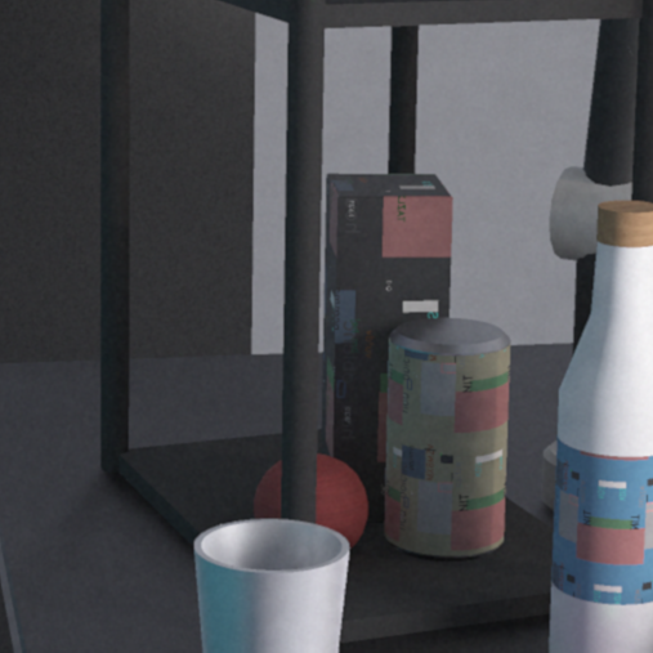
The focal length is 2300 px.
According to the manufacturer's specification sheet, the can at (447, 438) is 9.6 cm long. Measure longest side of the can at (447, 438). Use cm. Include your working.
Physical span ~ 9.6 cm (given)
So the length is 9.6 cm.
